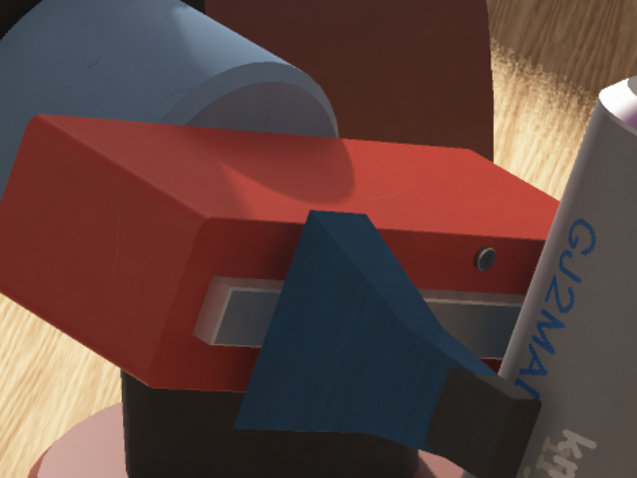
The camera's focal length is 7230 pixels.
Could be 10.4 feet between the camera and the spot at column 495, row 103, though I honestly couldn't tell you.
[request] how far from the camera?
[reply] 7.6 feet
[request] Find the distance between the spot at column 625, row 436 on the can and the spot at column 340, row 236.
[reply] 0.2 feet
